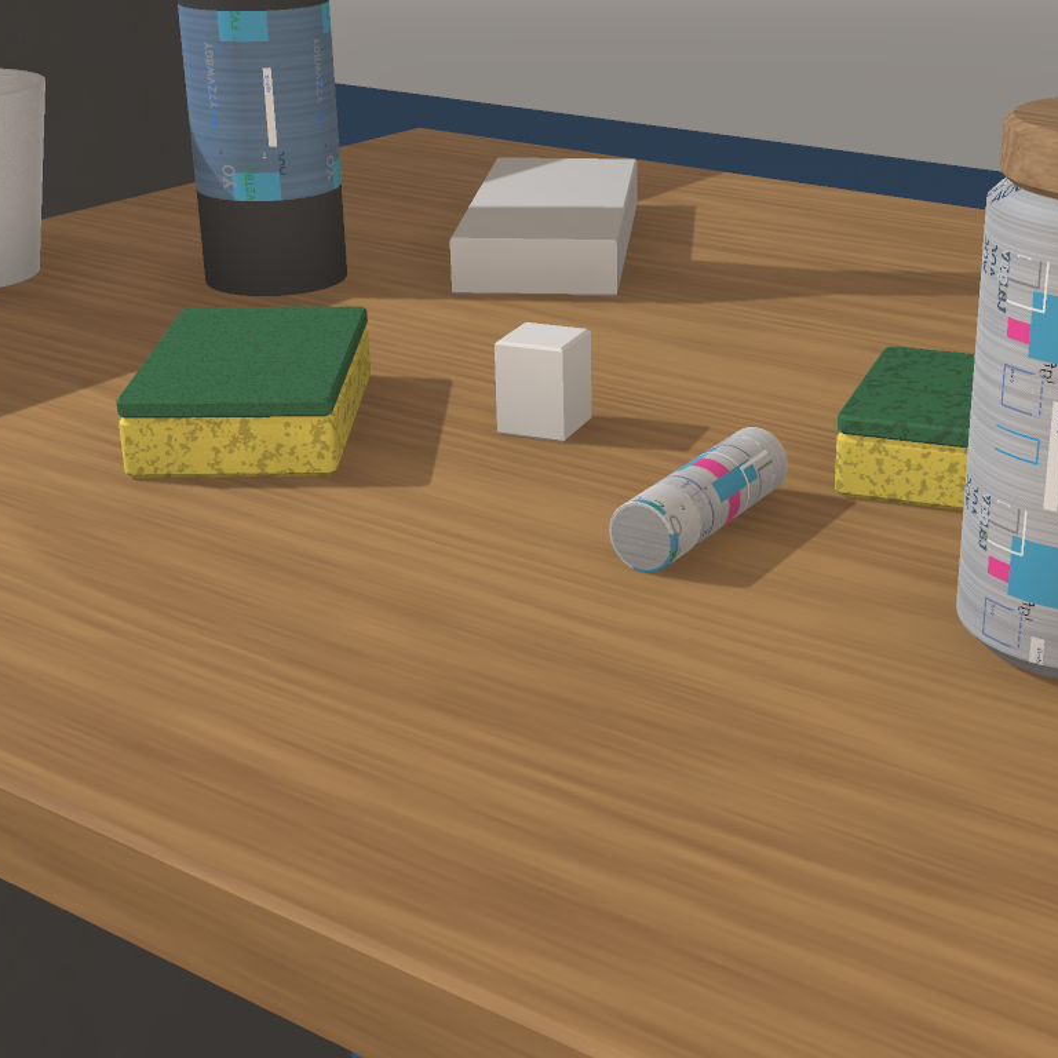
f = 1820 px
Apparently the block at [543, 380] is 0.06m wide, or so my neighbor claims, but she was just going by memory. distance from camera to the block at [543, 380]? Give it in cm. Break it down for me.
True size ≈ 3.2 cm
Opposite edges: (496, 383), (590, 381)
Size in pixels = √((590 - 496)² + (383 - 381)²) = 94 px
Distance = focal length · true size / size in pixels = 1820 · 3.2 / 94 = 62.0 cm
